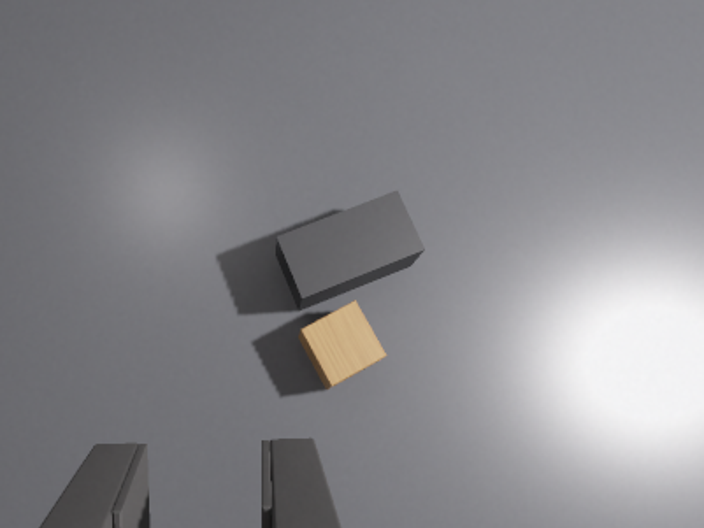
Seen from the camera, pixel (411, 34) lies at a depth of 43cm.
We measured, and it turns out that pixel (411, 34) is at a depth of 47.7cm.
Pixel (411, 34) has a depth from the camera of 47.7cm.
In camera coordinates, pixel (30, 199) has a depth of 42.7cm.
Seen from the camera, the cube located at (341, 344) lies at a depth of 39.6cm.
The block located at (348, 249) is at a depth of 39.9cm.
